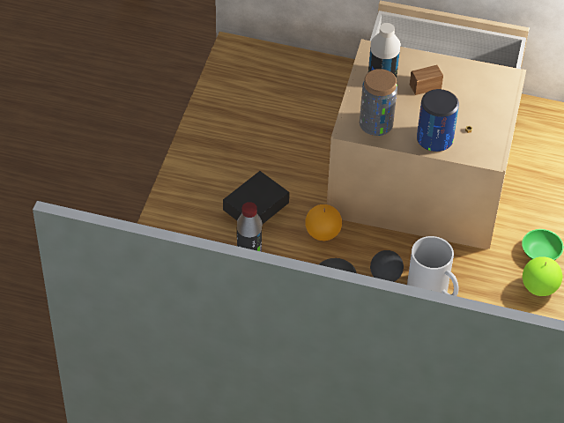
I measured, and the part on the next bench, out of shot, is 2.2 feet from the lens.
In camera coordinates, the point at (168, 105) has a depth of 15.2 feet.
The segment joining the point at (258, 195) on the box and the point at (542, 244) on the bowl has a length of 2 feet.
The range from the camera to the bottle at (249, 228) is 10.2 feet.
